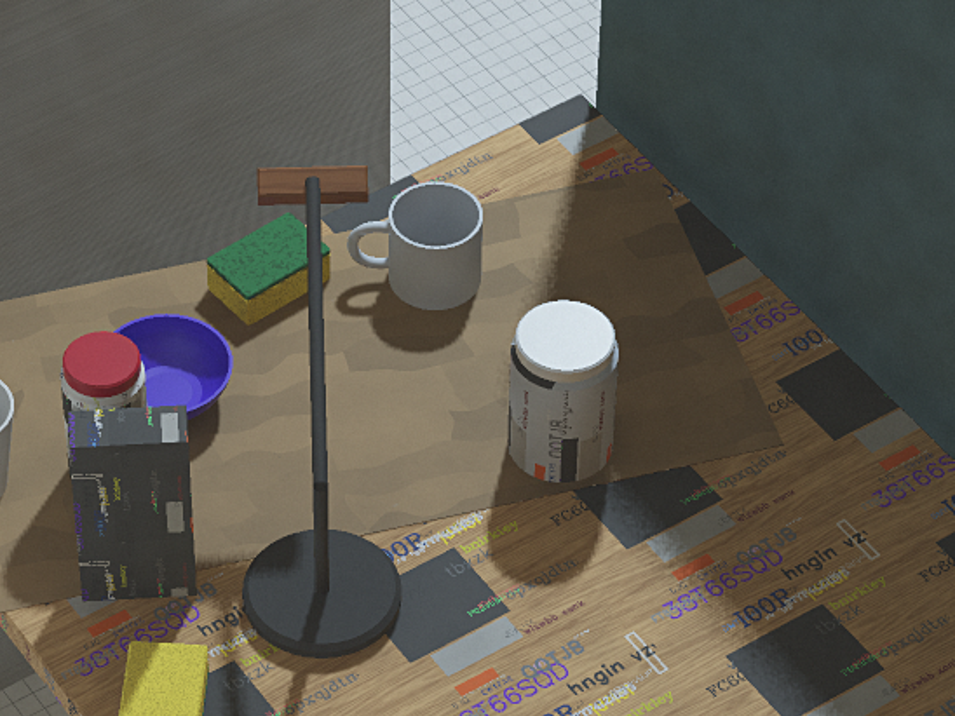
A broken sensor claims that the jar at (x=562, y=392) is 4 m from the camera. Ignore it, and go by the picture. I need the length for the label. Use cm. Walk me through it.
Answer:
Distance: about 333.3 cm
Endpoints: (558, 482), (567, 302)
Size in pixels = sqrt((567 - 558)^2 + (482 - 302)^2) = 180 px
Focal length: about 3990 px
True size = distance * size in pixels / focal length = 333.3 * 180 / 3990 = 15.0 cm
